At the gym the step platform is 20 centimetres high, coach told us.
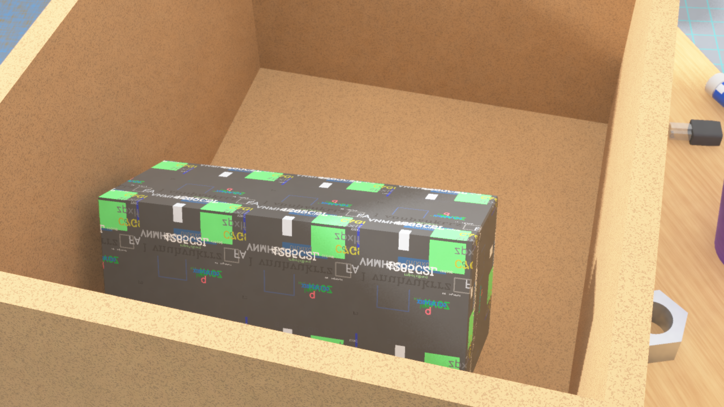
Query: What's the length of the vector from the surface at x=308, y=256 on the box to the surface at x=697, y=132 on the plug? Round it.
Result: Roughly 36 centimetres.
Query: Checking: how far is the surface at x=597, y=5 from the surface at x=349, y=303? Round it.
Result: Roughly 30 centimetres.
